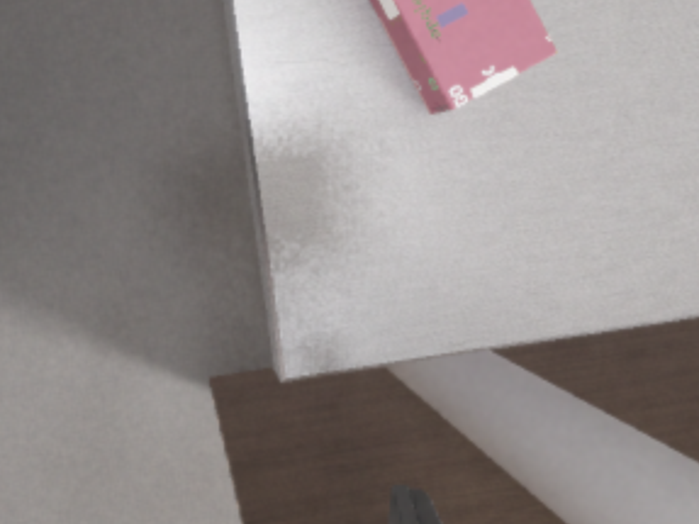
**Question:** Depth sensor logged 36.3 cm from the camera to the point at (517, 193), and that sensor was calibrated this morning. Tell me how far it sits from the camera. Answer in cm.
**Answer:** The distance from the camera to the point at (517, 193) is 36.3 cm.

